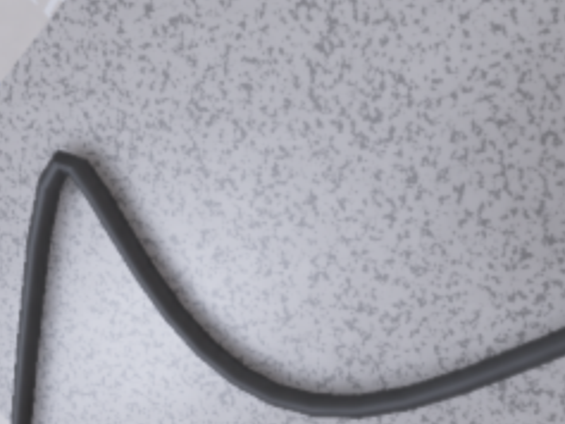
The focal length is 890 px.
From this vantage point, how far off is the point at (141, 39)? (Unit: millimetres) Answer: It's about 183 mm away.
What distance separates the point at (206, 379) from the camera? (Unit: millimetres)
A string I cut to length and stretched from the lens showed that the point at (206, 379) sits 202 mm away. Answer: 202 mm from the camera.
